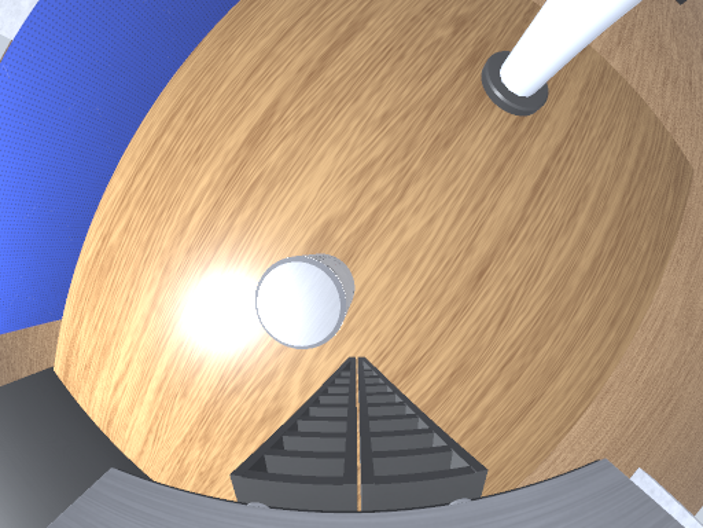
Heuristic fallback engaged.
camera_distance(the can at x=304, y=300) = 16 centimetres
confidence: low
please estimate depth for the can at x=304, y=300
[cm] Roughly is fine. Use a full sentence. The camera is separated from the can at x=304, y=300 by 23 centimetres.
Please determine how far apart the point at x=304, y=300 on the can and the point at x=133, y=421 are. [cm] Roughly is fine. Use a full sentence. The segment joining the point at x=304, y=300 on the can and the point at x=133, y=421 has a length of 43 centimetres.
